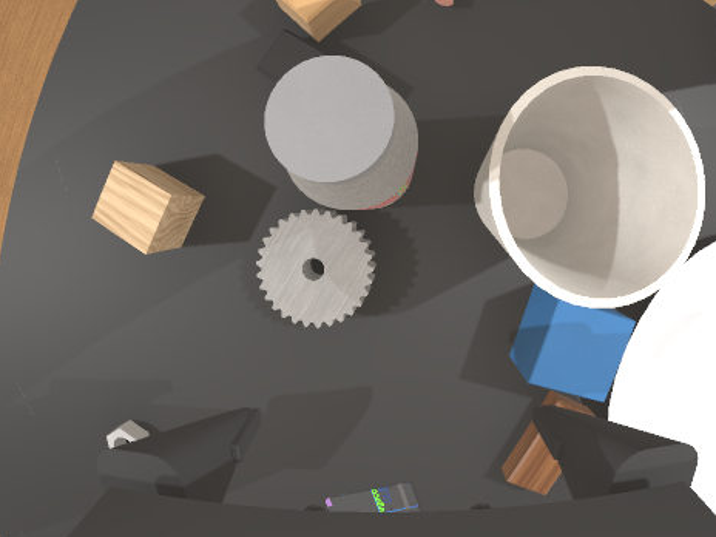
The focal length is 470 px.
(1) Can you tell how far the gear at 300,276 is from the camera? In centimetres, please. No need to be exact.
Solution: roughly 22 centimetres
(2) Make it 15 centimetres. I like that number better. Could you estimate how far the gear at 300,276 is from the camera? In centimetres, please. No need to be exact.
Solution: roughly 22 centimetres
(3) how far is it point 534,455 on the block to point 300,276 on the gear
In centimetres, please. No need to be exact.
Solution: roughly 16 centimetres
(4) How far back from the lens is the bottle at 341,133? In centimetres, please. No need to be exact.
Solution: roughly 10 centimetres
